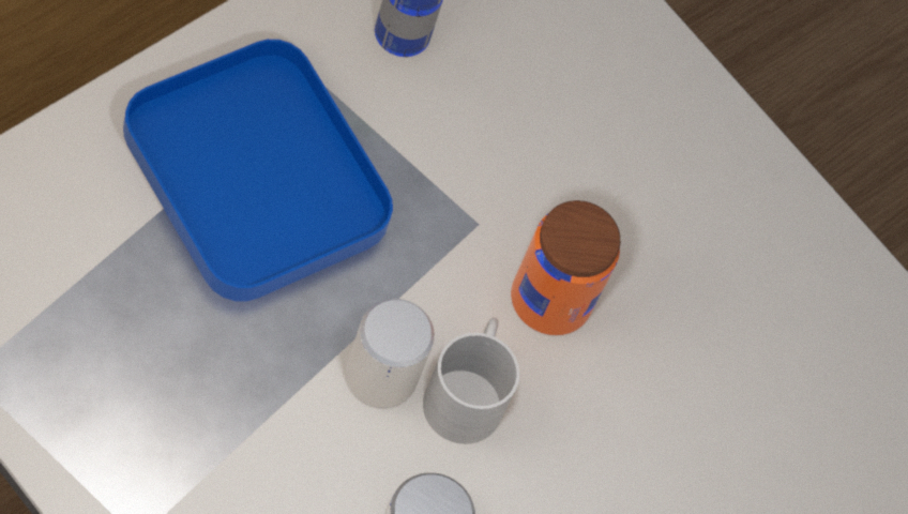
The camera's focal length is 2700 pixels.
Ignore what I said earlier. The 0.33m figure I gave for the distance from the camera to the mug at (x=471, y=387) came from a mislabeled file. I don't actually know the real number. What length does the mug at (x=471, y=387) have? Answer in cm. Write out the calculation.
Distance ≈ 269.9 cm
Edges: (445, 438), (495, 338)
Span in pixels = √((495 - 445)² + (438 - 338)²) = 112 px
Real span = distance × span in pixels / focal length = 269.9 × 112 / 2700 = 11.2 cm
